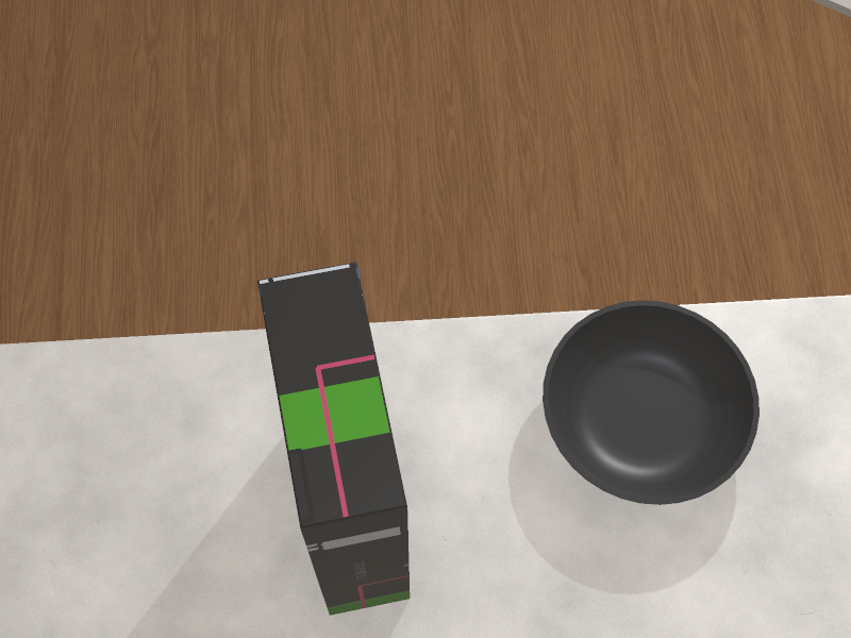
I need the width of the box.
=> 40 mm
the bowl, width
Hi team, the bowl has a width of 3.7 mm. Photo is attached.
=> That 3.7 mm doesn't fit this picture. I'd estimate 110 mm.
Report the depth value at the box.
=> 498 mm
